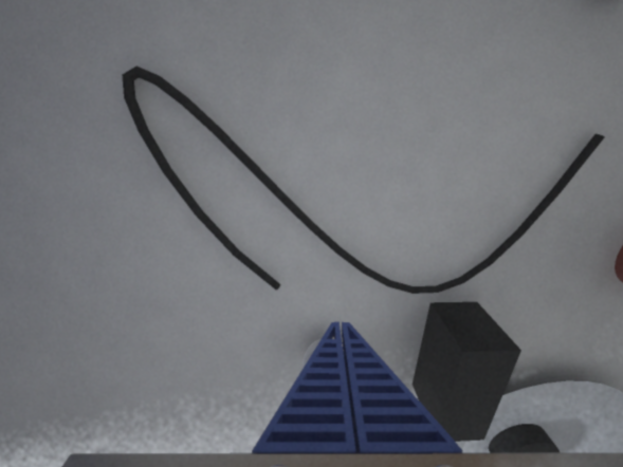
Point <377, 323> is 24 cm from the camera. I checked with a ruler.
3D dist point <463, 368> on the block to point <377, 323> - 7 cm
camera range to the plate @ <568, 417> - 30 cm
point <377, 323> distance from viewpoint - 24 cm
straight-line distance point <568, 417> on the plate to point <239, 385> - 35 cm
